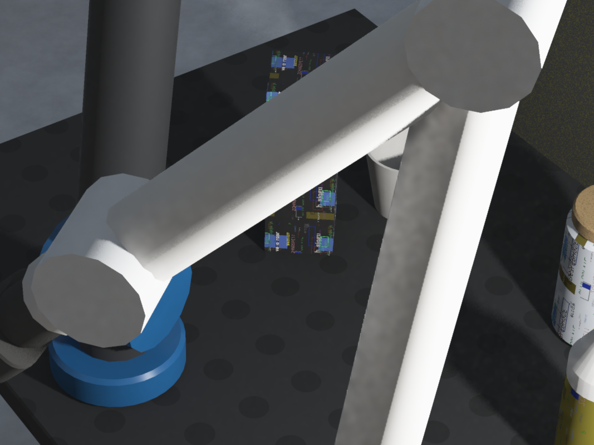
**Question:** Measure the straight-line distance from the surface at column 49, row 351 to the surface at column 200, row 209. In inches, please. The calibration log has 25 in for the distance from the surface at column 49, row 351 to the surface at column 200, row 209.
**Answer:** 25

